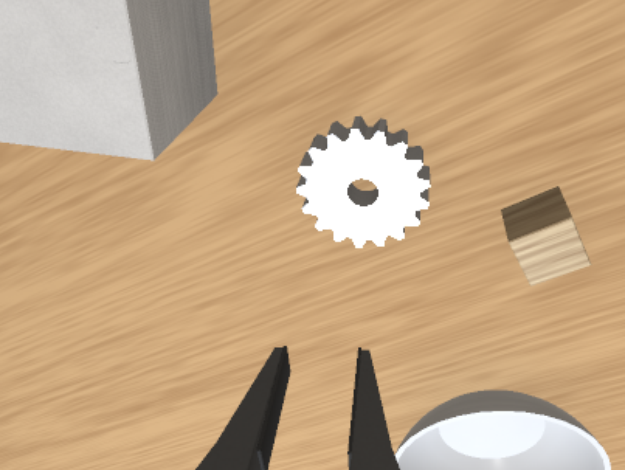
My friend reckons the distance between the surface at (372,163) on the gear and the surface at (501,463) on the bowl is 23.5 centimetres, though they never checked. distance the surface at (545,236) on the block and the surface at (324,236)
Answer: Straight-line distance, the surface at (545,236) on the block to the surface at (324,236): 9.7 centimetres.
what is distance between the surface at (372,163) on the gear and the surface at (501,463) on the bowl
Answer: Measured point to point, the surface at (372,163) on the gear and the surface at (501,463) on the bowl are 22.1 centimetres apart.
